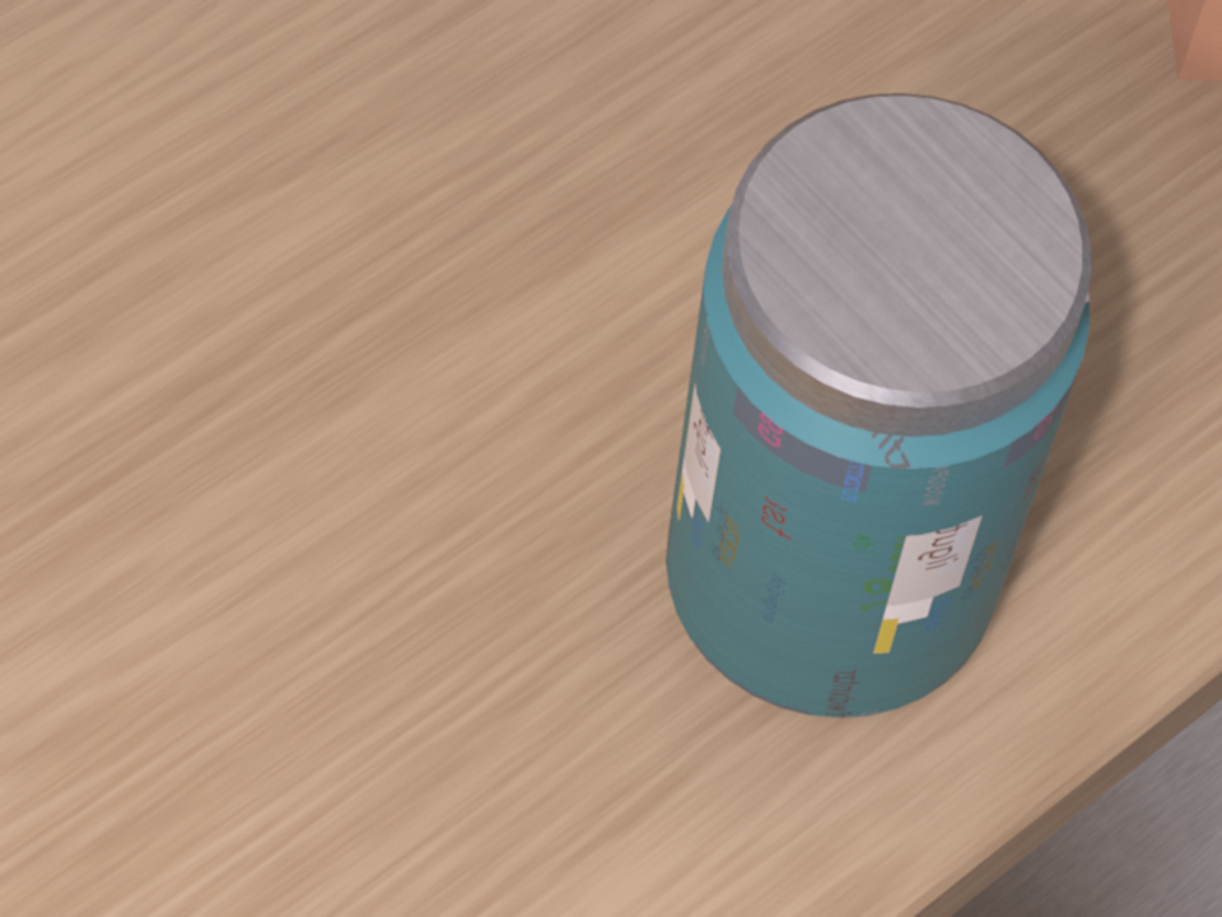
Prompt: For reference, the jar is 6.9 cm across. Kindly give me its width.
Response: 6.9 cm

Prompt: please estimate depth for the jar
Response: 58.5 cm

